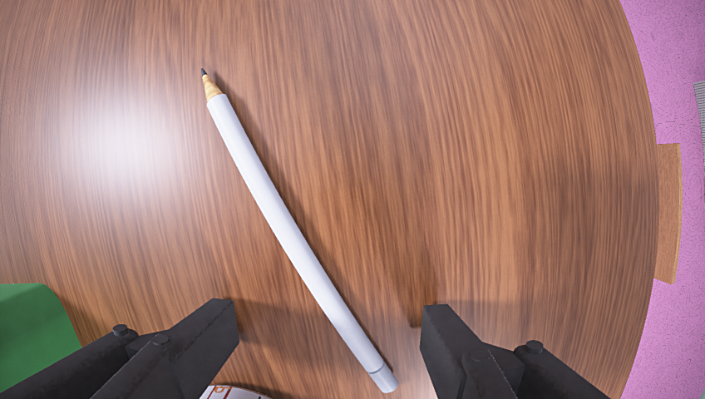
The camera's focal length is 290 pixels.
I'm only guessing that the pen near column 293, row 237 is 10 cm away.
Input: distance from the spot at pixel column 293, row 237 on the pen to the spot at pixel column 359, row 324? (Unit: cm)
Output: 4 cm
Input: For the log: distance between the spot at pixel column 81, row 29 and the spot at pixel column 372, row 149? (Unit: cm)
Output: 16.2 cm
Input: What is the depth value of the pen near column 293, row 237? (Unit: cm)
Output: 8.7 cm
